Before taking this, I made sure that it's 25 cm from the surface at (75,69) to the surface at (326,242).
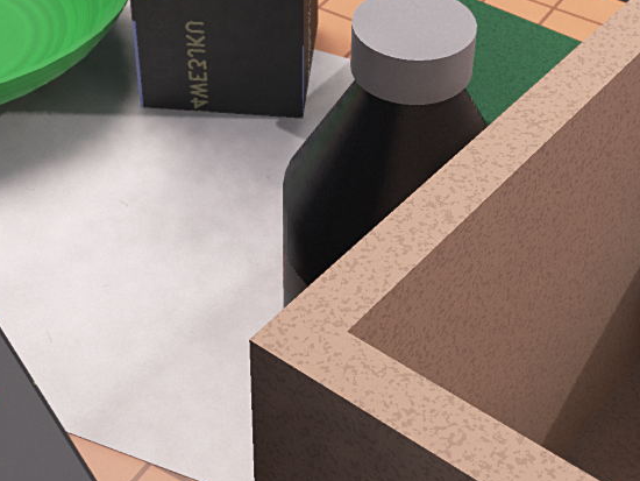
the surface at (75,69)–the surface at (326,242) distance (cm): 25
